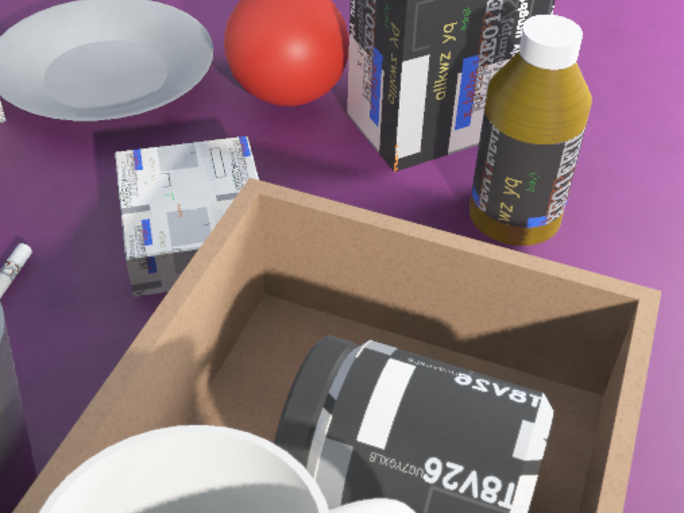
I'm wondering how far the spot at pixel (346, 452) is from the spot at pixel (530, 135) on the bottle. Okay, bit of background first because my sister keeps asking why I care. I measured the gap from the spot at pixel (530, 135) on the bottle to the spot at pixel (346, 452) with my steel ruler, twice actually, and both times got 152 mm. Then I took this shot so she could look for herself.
152 mm

